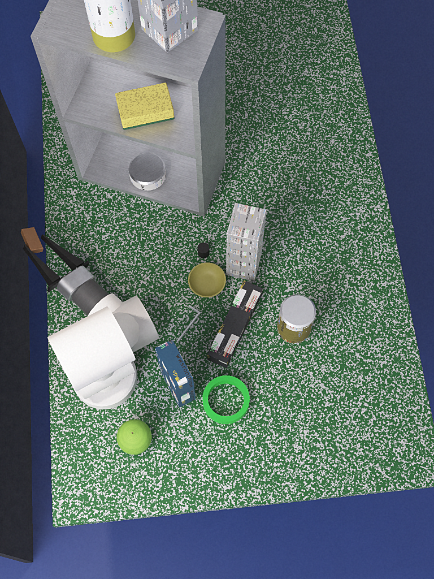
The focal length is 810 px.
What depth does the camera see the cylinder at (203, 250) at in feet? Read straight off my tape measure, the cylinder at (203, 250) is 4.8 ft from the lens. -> 4.8
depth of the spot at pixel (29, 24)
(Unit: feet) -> 7.8
